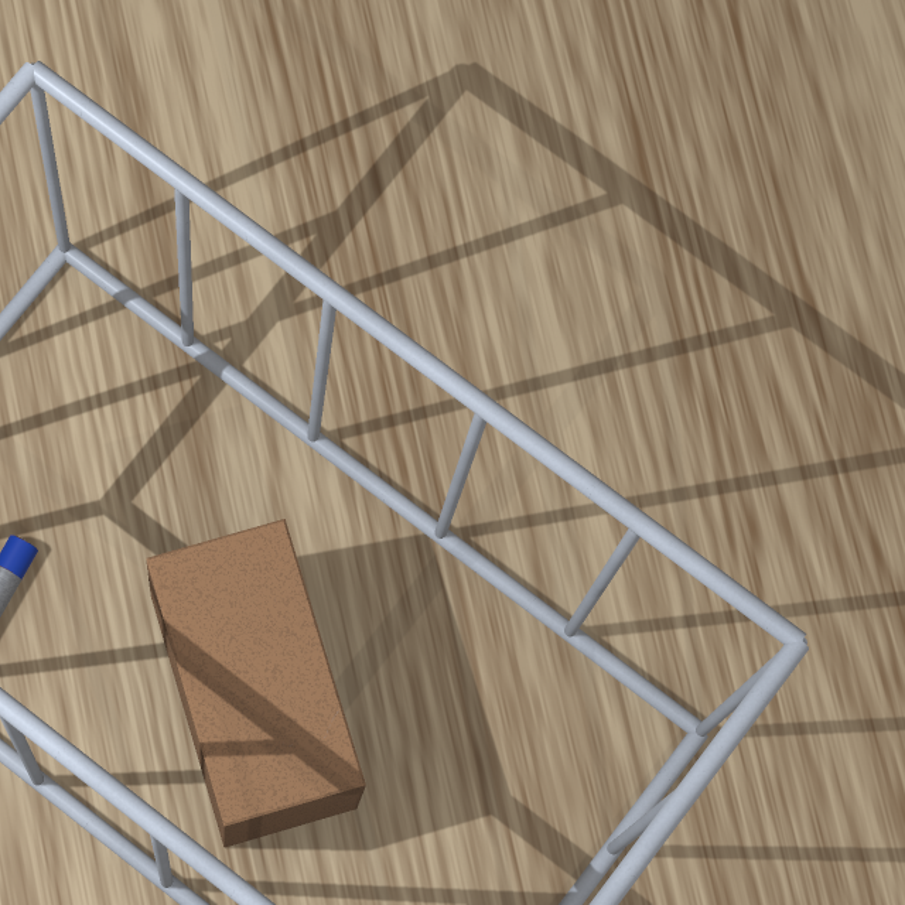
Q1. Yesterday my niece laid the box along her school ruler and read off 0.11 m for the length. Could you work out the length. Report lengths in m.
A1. 0.11 m

